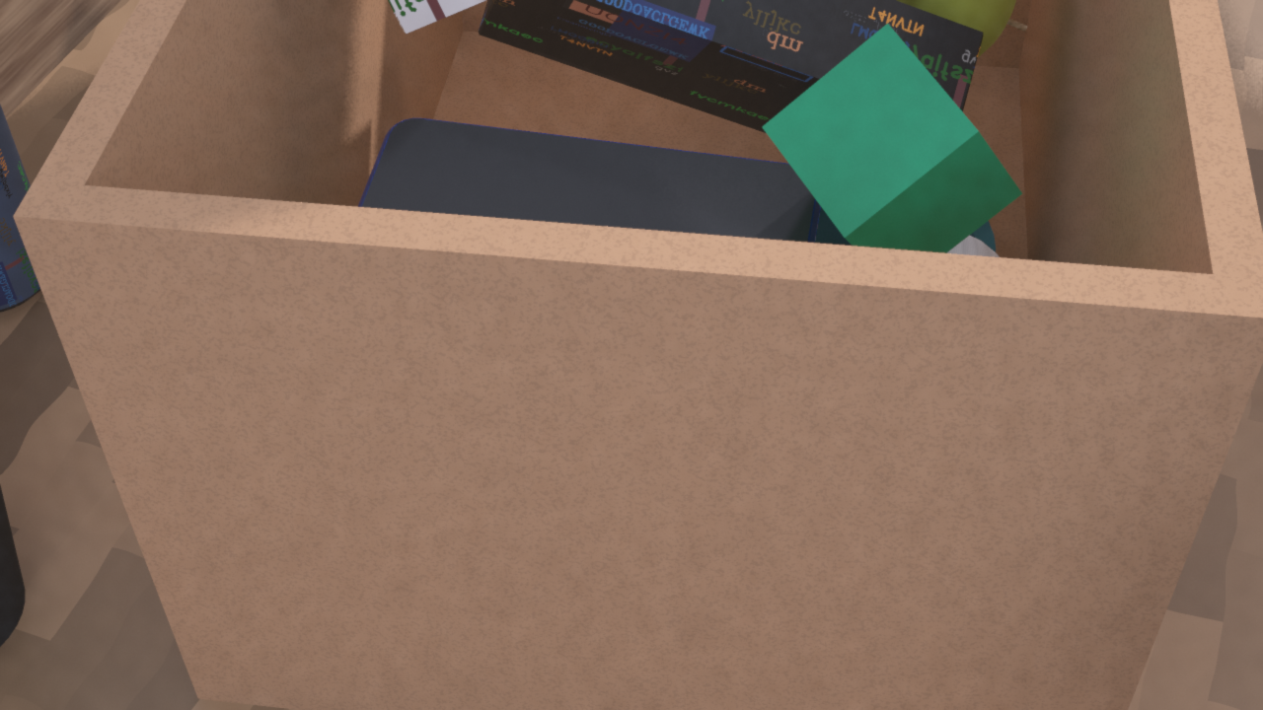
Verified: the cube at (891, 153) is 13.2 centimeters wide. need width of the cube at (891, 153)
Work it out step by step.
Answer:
Actual span ≈ 13.2 cm (given)
There's nothing to calculate: the width is 13.2 cm.
